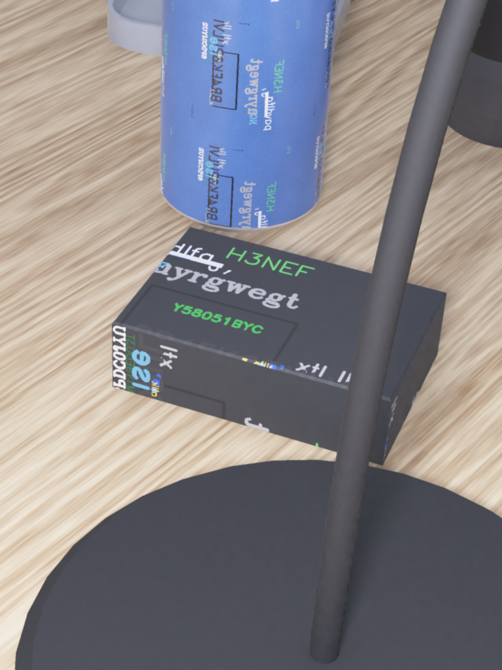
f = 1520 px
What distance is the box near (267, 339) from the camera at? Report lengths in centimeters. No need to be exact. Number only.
50
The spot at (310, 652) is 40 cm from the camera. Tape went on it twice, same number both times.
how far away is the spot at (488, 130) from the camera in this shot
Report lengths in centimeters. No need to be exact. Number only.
65
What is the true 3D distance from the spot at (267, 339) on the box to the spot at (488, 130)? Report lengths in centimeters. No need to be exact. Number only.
21
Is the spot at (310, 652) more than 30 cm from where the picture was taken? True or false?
True
